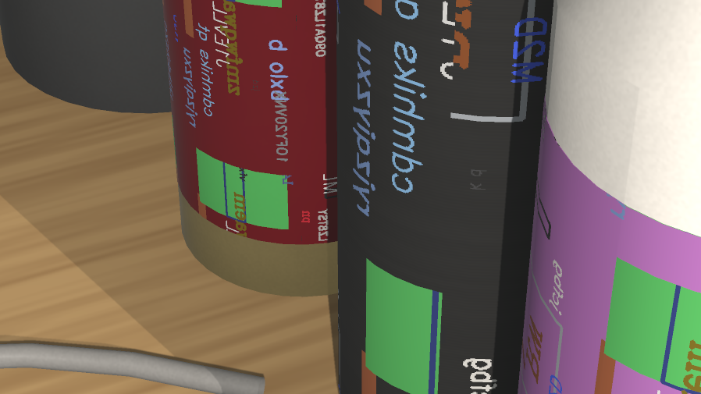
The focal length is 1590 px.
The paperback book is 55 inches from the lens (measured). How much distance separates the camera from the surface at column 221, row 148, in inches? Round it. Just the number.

13

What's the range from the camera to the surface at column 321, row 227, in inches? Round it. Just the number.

13

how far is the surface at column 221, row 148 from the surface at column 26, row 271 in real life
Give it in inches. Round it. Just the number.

2

